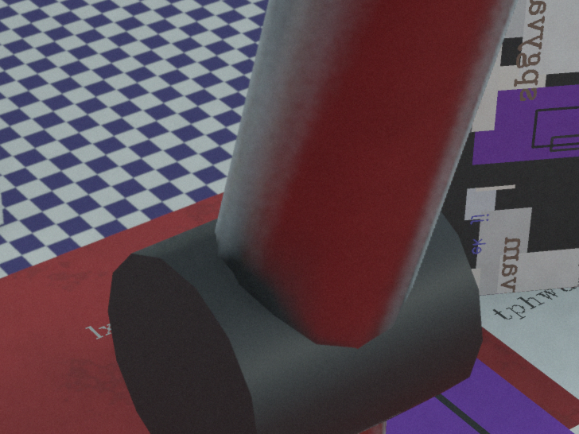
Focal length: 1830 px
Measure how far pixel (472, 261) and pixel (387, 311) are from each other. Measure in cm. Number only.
31.7

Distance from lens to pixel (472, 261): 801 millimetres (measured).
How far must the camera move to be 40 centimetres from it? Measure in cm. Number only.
40.1

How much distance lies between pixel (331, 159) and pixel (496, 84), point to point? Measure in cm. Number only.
32.6

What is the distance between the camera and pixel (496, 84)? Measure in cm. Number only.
75.2

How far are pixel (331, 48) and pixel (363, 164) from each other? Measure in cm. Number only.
3.4

